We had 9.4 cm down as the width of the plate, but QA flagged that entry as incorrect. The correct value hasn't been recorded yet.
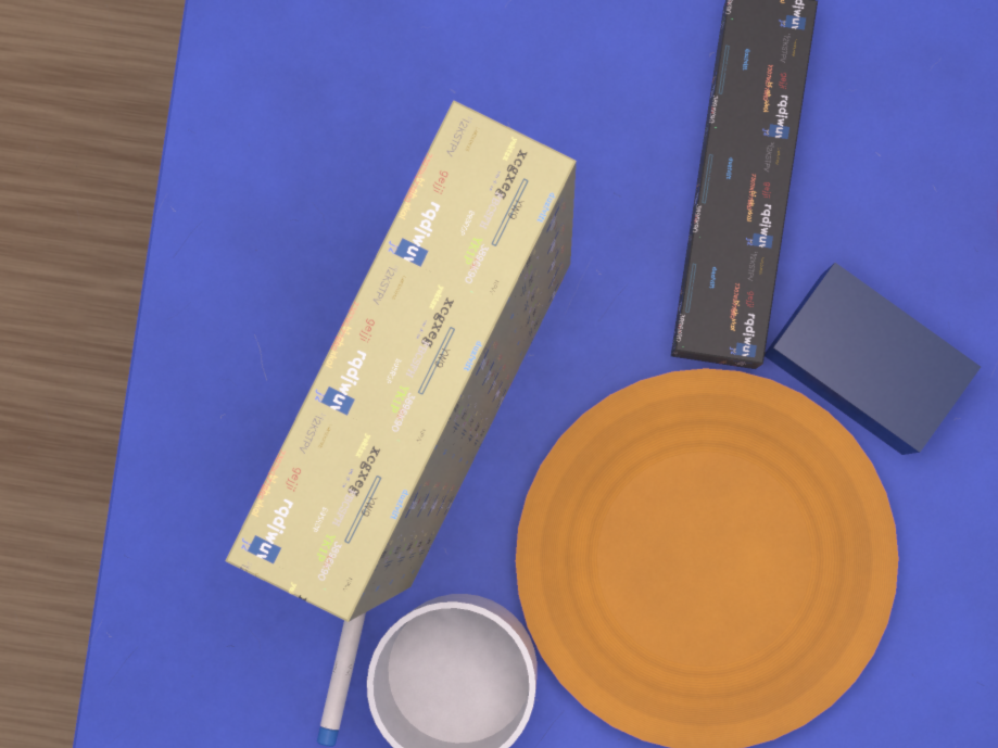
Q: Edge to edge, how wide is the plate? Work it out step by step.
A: Depth ≈ 97.9 cm
Edges: (572, 425), (841, 694)
Apparent size = sqrt((841 - 572)^2 + (694 - 425)^2) = 380 px
Focal length ≈ 1850 px
Real size = depth * apparent size / focal length = 97.9 * 380 / 1850 = 20.1 cm
